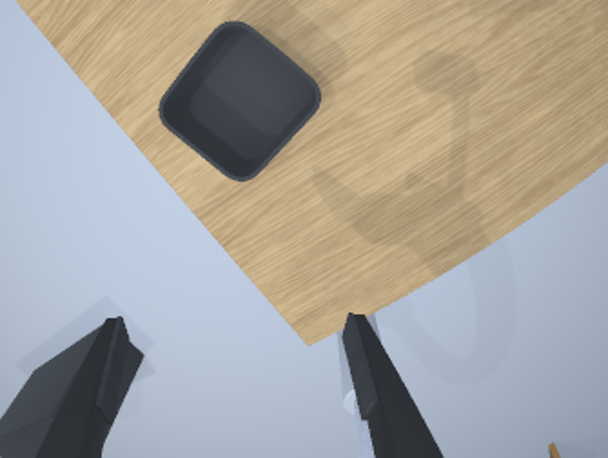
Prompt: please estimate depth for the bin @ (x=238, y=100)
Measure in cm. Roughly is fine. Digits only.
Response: 43

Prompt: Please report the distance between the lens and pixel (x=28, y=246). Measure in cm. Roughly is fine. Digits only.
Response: 120

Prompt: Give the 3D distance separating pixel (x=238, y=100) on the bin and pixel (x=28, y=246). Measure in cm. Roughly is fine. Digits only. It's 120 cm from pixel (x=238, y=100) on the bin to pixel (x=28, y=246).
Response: 120

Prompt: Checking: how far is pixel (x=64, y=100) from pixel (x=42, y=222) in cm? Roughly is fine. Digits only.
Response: 45

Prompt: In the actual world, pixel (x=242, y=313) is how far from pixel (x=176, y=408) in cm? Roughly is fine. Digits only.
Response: 65

